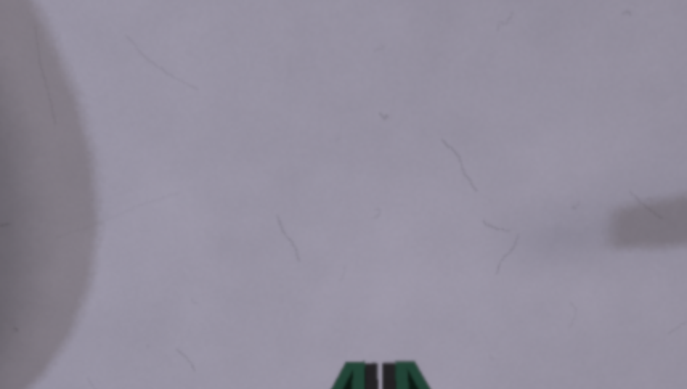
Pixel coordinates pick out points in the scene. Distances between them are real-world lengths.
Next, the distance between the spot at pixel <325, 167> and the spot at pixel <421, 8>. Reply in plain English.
About 3.5 cm, straight-line.

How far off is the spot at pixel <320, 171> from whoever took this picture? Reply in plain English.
14.2 cm or so.

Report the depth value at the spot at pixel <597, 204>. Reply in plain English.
Depth: 14.3 cm.

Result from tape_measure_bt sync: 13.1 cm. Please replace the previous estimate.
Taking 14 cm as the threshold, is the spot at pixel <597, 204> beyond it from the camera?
no

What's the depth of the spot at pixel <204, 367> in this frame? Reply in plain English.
14.9 cm.

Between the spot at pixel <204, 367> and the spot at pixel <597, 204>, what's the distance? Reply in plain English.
It comes to 8.5 cm.

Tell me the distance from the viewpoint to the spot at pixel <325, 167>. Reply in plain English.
Depth: 13 cm.

